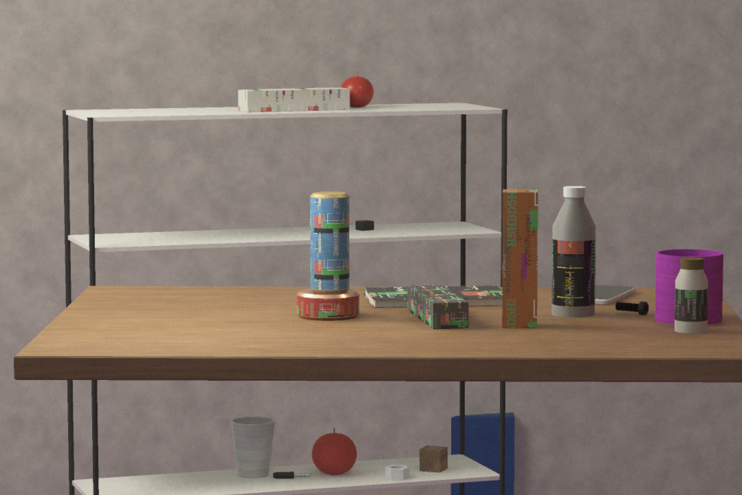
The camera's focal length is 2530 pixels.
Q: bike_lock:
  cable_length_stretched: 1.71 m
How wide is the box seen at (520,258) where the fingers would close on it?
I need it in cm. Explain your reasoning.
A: Depth ≈ 333.3 cm
Endpoints: (503, 258), (537, 258)
Span in pixels = 537 - 503 = 34 px
True span = depth · span in pixels / focal length = 333.3 · 34 / 2530 = 4.5 cm
